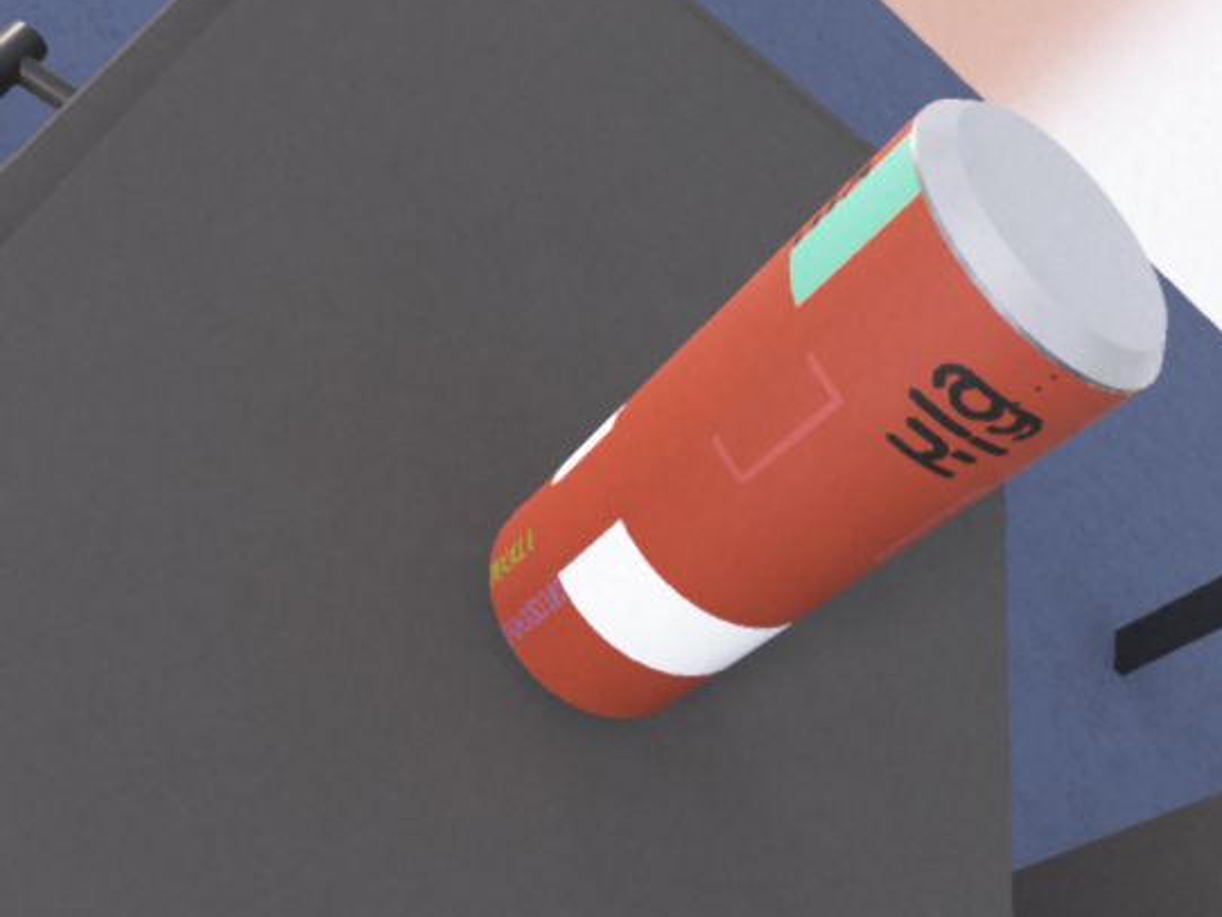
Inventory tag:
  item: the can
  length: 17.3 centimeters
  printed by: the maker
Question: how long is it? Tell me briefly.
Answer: The longest visible dimension of the can is 17.3 centimeters.

